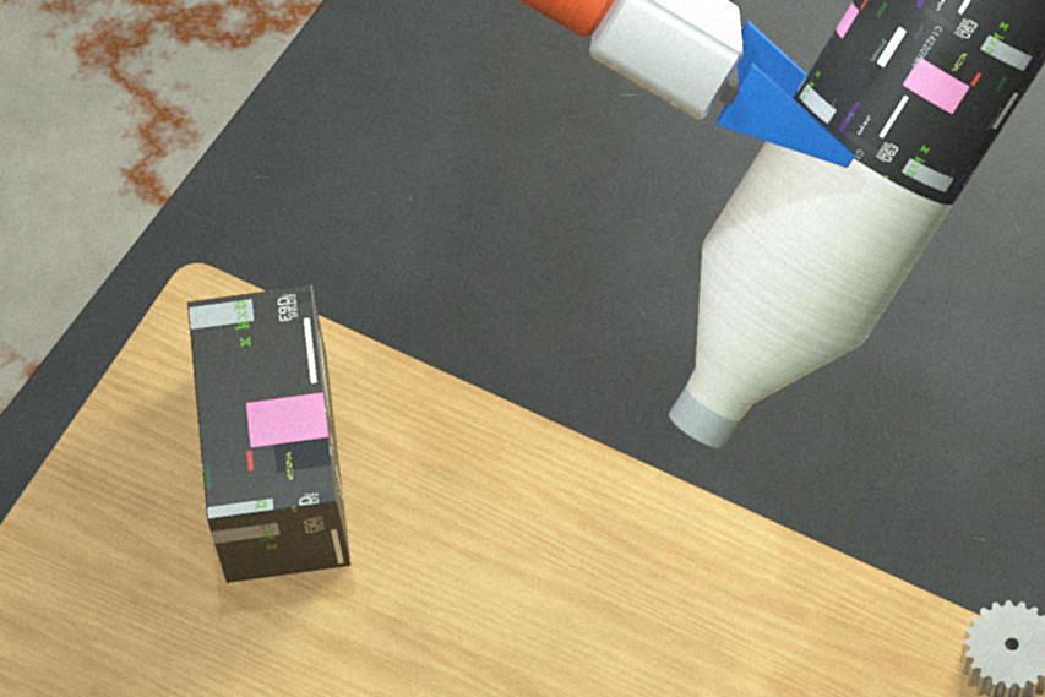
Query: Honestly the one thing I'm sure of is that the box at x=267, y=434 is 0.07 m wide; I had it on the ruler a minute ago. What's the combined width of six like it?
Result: 0.42 m
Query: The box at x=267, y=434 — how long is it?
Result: 0.15 m
